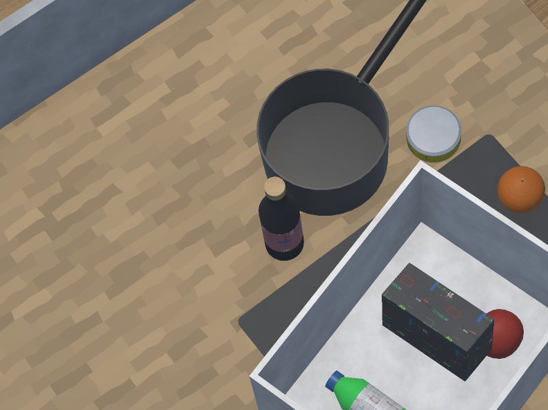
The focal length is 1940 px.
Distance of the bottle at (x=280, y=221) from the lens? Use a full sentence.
The distance from the camera to the bottle at (x=280, y=221) is 2.83 m.
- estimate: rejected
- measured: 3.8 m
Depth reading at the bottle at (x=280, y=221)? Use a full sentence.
The range from the camera to the bottle at (x=280, y=221) is 3.8 m.
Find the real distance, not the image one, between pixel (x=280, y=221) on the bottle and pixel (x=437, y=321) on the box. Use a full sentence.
The segment joining pixel (x=280, y=221) on the bottle and pixel (x=437, y=321) on the box has a length of 0.38 m.
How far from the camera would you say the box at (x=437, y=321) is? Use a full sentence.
Along the camera's viewing axis, the box at (x=437, y=321) is 3.66 m out.
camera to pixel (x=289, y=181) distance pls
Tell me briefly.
The camera sees pixel (x=289, y=181) at a depth of 3.89 m.
